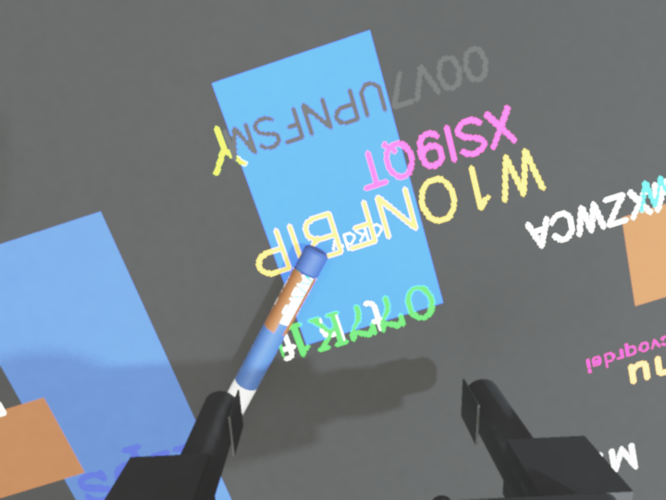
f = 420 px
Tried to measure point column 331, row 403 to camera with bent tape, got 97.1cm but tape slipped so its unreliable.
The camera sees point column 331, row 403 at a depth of 18.4cm.
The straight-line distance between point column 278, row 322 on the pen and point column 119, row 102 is 10cm.
